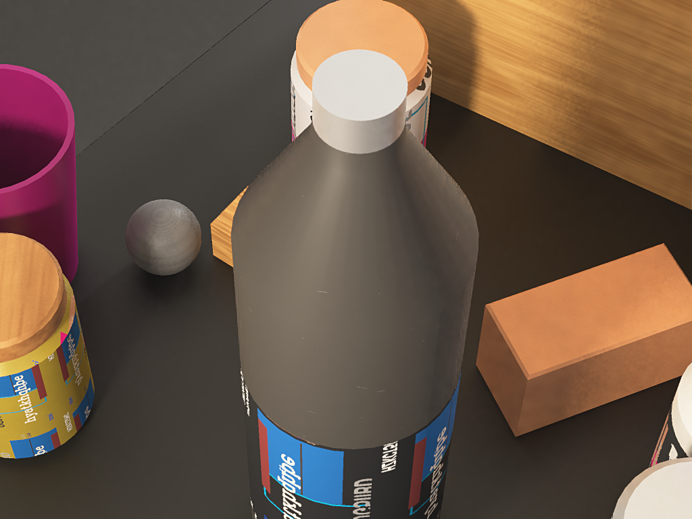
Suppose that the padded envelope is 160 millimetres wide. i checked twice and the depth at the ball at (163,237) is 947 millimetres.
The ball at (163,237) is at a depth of 947 millimetres.
